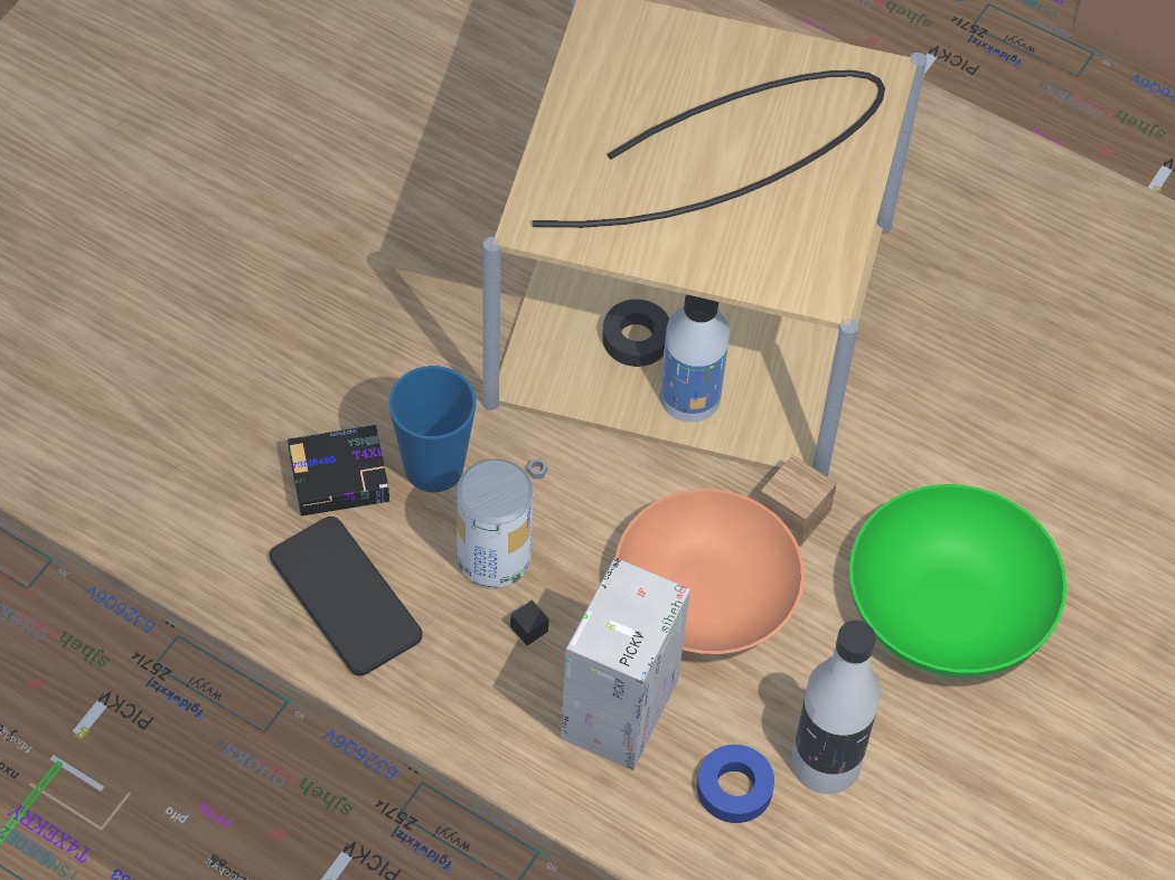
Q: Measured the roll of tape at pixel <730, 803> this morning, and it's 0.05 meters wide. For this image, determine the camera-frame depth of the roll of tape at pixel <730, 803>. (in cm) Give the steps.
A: Actual size ≈ 5.0 cm (from the question)
Edge pixels: (697, 783), (773, 783)
Apparent size = 773 − 697 = 76 px
Focal length ≈ 2830 px
Distance from the camera = focal length × actual size / apparent size = 2830 × 5.0 / 76 = 186.2 cm
